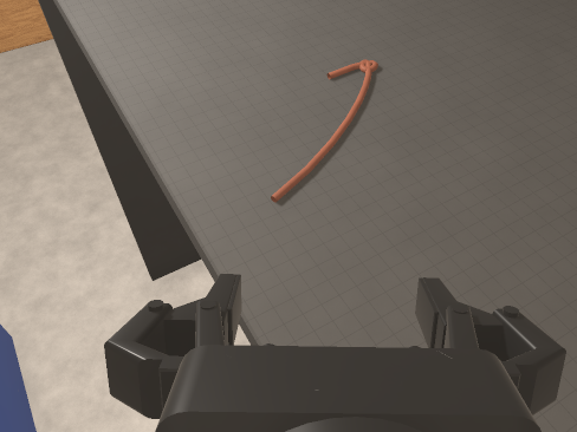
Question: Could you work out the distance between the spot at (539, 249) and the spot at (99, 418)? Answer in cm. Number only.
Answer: 106.4

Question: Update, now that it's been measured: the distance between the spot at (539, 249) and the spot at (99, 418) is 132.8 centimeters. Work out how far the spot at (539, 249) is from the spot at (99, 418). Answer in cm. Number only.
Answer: 132.8

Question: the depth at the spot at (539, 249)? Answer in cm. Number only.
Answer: 47.5

